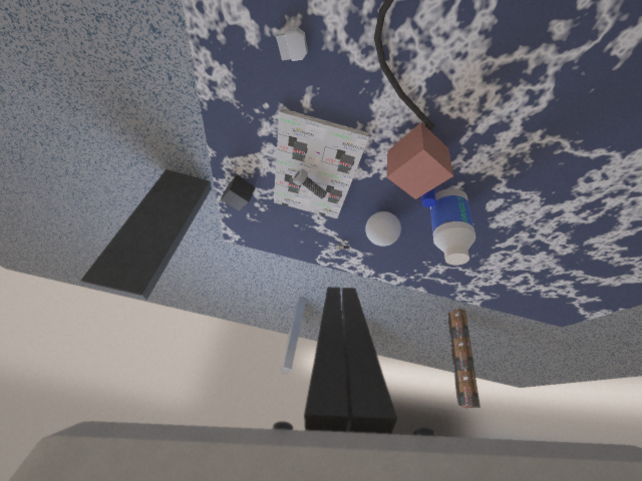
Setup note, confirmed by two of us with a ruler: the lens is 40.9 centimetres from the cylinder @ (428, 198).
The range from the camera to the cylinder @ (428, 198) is 40.9 centimetres.
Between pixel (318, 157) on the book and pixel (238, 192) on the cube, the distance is 16.3 centimetres.
